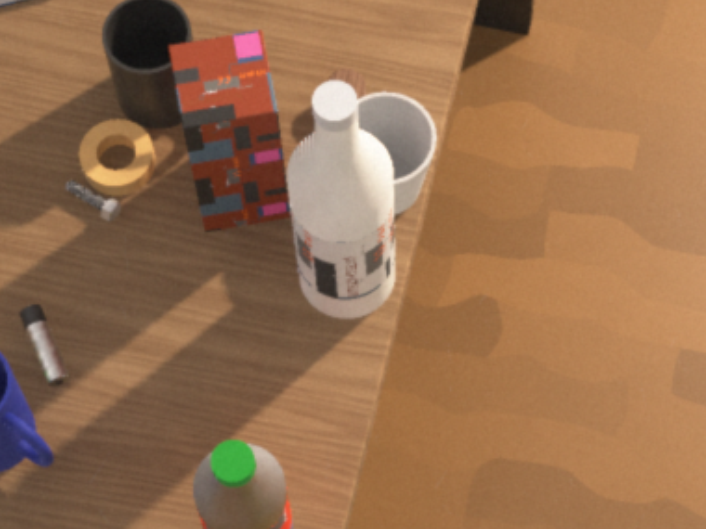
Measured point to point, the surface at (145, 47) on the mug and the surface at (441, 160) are 2.3 feet apart.
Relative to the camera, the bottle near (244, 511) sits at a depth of 5.1 feet.
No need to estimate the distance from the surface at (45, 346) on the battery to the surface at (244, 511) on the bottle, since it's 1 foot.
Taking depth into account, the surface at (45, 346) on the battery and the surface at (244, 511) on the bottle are 1 foot apart.
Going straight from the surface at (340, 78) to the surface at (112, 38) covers 0.7 feet.
